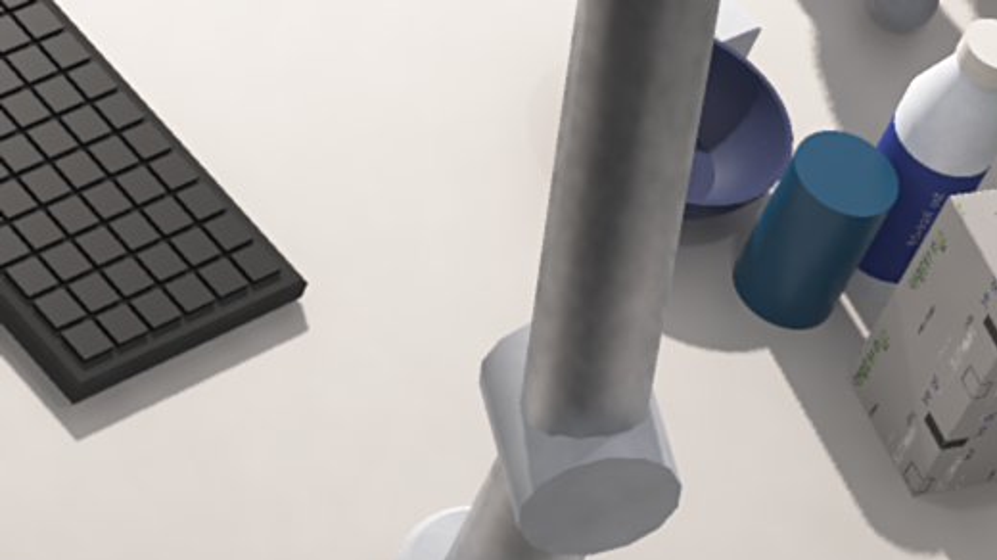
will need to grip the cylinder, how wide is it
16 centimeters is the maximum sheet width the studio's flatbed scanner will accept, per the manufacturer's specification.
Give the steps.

Distance from the camera ≈ 229.9 cm
Endpoints: (767, 203), (861, 256)
Span in the image = √((861 - 767)² + (256 - 203)²) = 108 px
Focal length ≈ 5060 px
Real span = distance from the camera × span in the image / focal length = 229.9 × 108 / 5060 = 4.9 cm
